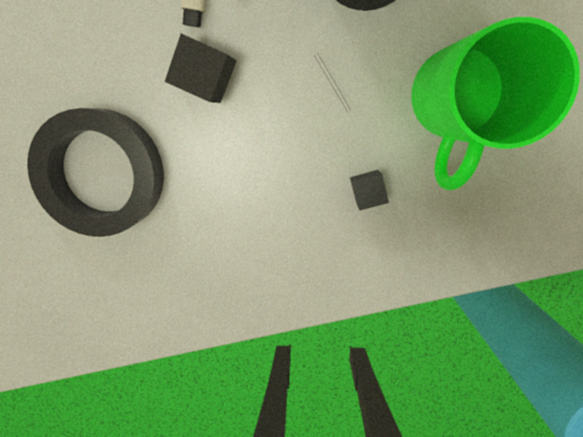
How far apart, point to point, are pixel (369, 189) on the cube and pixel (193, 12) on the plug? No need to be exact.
20 cm
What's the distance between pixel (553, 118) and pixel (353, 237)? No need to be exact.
18 cm
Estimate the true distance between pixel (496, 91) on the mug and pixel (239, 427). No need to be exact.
116 cm
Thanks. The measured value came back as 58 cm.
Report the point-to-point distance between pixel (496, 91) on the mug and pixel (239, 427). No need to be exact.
58 cm
